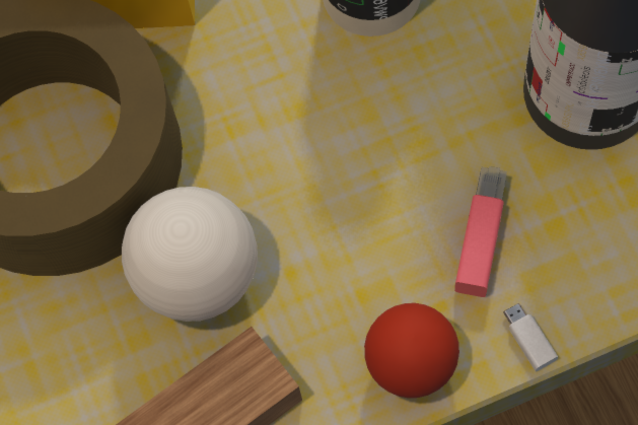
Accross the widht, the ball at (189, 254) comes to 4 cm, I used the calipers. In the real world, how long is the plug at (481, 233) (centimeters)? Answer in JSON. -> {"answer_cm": 4.3}
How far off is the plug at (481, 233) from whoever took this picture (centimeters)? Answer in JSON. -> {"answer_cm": 46.4}
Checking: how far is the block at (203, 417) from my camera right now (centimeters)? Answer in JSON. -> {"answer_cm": 43.9}
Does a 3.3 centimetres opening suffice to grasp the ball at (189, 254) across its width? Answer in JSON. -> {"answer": false}
